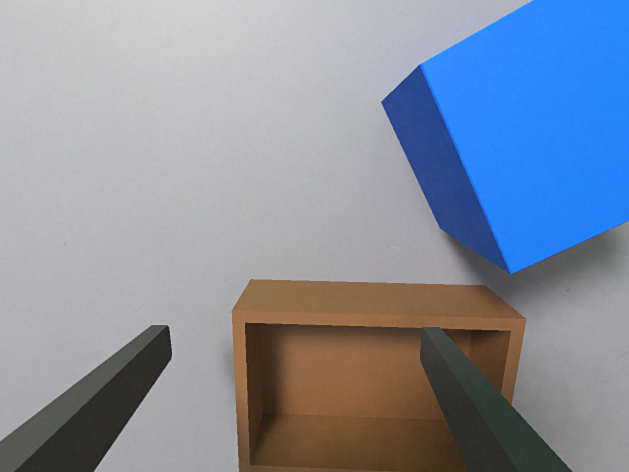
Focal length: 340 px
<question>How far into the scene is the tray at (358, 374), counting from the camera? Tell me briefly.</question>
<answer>Maybe 159 millimeters.</answer>
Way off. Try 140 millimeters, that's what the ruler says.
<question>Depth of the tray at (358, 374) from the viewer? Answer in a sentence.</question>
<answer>The stated value is 140 millimeters.</answer>
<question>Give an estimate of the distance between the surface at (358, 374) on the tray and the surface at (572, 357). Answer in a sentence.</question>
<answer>It comes to 87 millimeters.</answer>
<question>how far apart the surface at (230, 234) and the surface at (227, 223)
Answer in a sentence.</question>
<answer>I get 4 millimeters.</answer>
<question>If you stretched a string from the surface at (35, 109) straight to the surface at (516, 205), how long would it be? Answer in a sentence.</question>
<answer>It comes to 158 millimeters.</answer>
